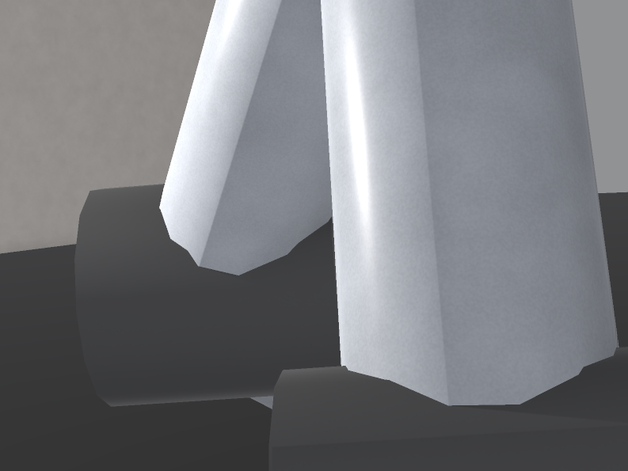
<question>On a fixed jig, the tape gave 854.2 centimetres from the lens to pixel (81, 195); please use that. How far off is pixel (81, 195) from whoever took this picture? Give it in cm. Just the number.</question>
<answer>854.2</answer>
